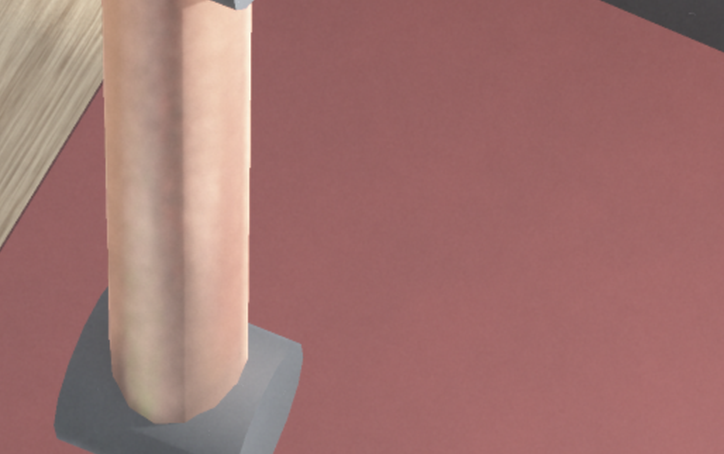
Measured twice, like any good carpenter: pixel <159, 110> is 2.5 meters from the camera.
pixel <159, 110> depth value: 2.5 meters
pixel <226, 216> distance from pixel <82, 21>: 1.2 meters
